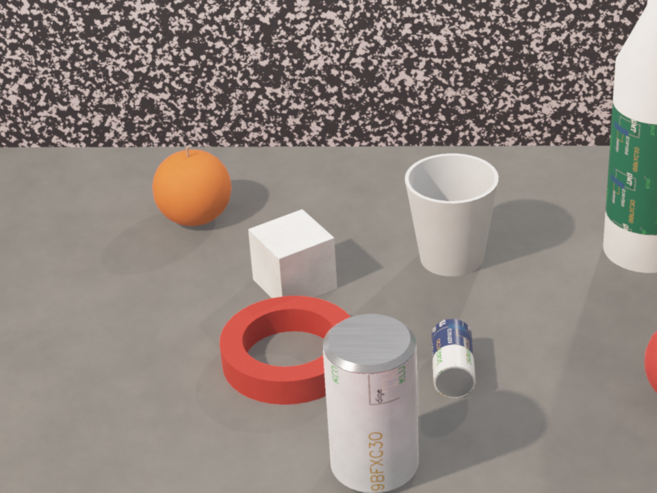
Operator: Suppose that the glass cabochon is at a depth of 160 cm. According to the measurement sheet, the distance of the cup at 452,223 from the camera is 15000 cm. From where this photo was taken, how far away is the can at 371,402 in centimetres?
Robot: 102.4 cm
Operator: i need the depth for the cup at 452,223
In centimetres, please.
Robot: That 15000 cm doesn't fit this picture. I'd estimate 125.4 cm.
